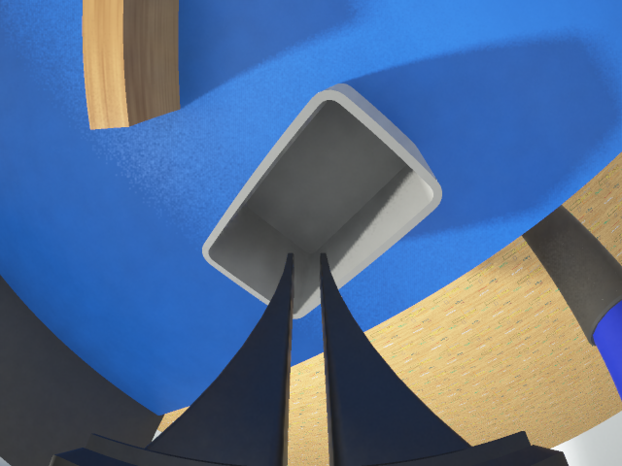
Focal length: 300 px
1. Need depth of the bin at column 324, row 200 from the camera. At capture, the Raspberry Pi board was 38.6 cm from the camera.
About 21.8 cm from the camera.
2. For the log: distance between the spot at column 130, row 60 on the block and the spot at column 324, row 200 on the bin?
About 16.1 cm, straight-line.
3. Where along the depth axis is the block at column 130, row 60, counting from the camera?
It's 13.5 cm away.
